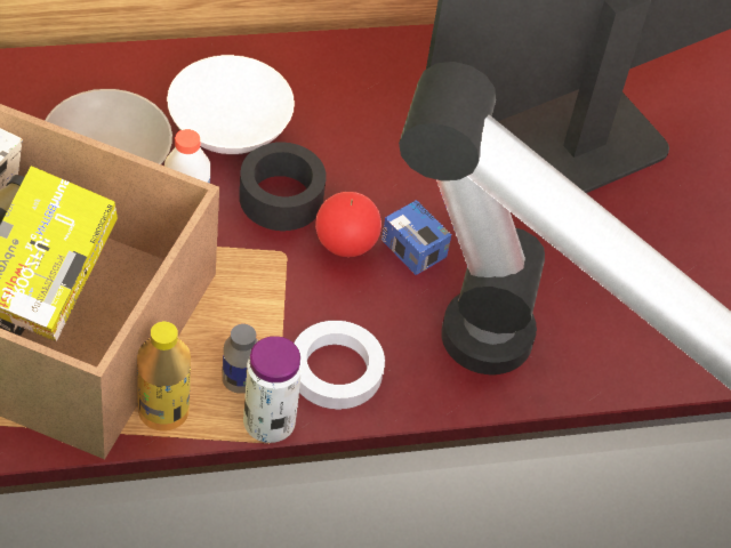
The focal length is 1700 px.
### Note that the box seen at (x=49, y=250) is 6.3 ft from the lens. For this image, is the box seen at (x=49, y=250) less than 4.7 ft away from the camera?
No.

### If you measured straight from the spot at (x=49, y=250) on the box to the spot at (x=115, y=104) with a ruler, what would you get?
1.3 ft.

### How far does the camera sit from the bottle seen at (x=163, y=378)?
6.2 ft.

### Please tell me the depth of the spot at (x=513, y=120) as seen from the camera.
7.6 ft.

